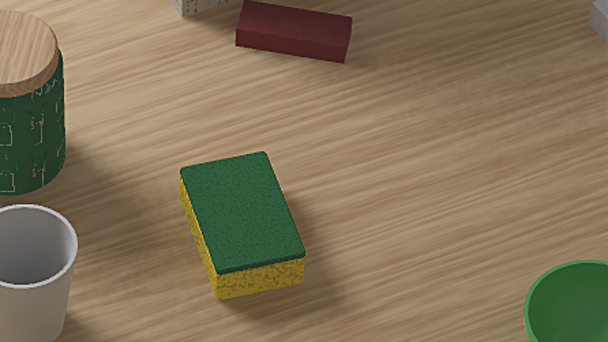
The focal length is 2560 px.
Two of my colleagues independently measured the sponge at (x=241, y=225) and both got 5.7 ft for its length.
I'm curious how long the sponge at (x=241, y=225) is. That 5.7 ft doesn't fit this picture. I'd estimate 0.4 ft.
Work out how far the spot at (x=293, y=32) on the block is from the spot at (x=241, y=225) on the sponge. 0.7 ft
